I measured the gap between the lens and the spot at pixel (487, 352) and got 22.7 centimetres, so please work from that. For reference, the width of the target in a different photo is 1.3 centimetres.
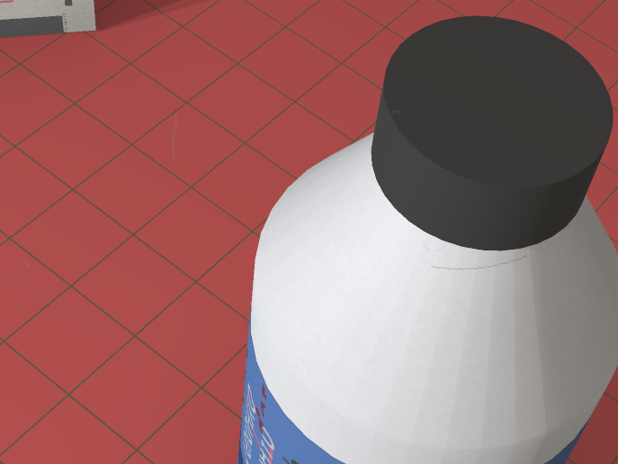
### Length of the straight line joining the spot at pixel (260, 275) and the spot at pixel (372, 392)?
~3.7 centimetres

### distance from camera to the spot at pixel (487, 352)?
22.7 centimetres

